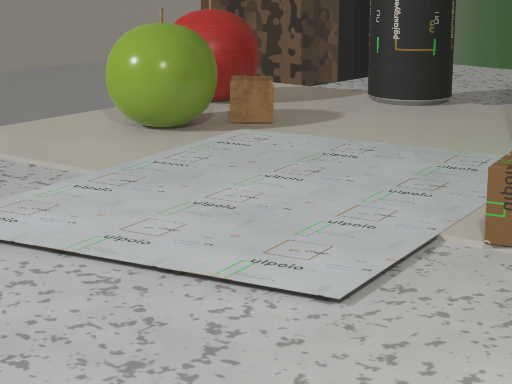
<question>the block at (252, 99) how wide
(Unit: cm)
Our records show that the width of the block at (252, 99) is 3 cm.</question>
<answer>3 cm</answer>
